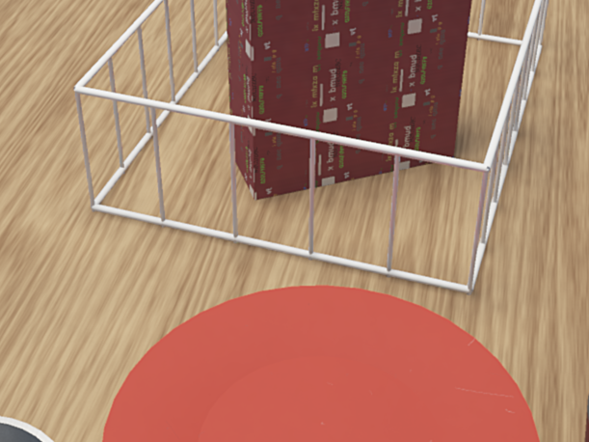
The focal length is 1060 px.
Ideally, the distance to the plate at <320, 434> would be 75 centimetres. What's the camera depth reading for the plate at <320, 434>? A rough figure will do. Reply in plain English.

Close to 58 centimetres.

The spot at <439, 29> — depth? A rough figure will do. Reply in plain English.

Roughly 71 centimetres.

